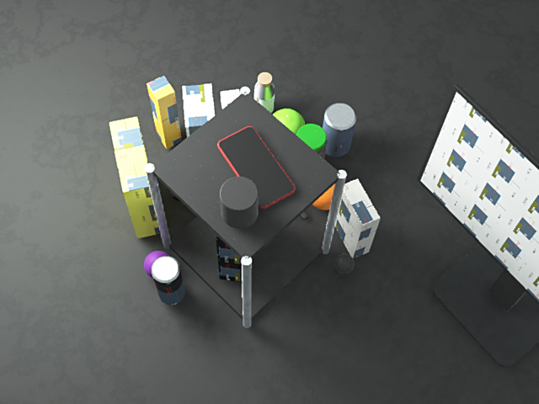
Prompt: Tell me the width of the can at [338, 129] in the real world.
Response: 0.06 metres.

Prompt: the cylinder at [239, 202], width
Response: 0.06 metres.

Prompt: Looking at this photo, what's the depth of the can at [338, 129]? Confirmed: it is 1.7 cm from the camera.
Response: I think there's been a mix-up: it looks like 1.67 metres, not 1.7 cm.

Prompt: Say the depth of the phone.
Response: 1.37 metres.

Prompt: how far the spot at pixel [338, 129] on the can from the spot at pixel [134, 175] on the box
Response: 0.44 metres.

